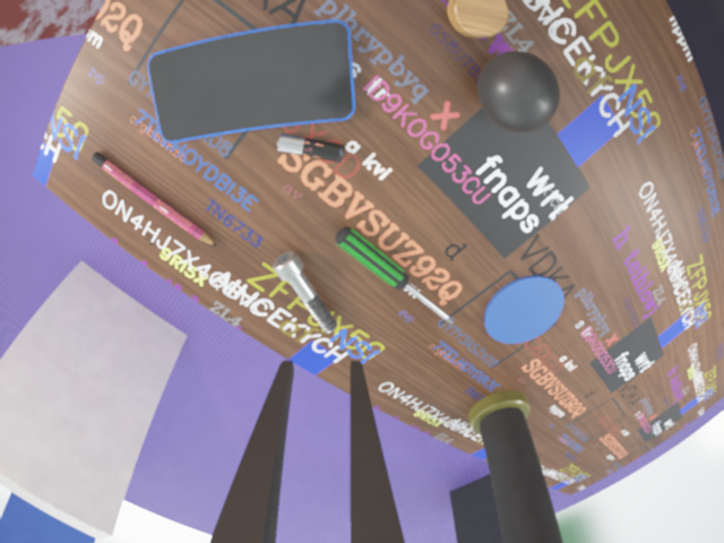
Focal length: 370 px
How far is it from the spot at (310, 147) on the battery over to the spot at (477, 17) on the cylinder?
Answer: It's about 15.6 cm.
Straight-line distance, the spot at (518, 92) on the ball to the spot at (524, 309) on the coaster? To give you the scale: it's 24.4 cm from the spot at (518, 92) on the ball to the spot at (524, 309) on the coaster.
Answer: The stated value is 24.4 cm.
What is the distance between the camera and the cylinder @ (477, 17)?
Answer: That's 20.4 cm.
